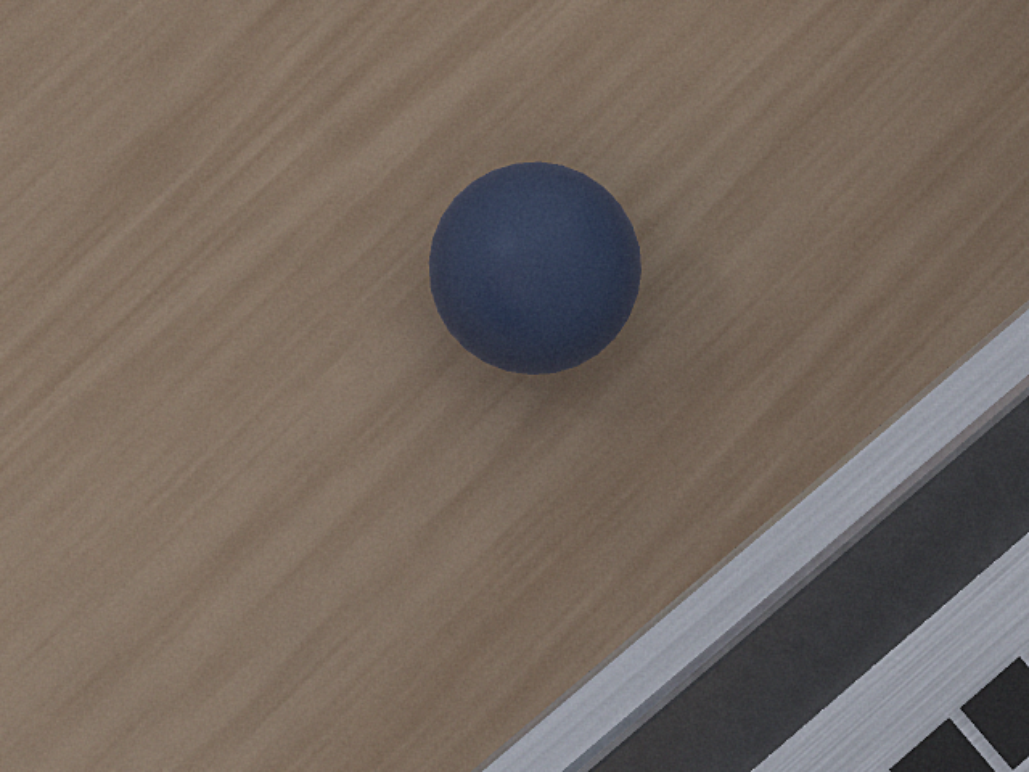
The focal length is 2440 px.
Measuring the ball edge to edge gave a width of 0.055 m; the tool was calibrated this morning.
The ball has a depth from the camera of 0.62 m.
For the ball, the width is 0.055 m.
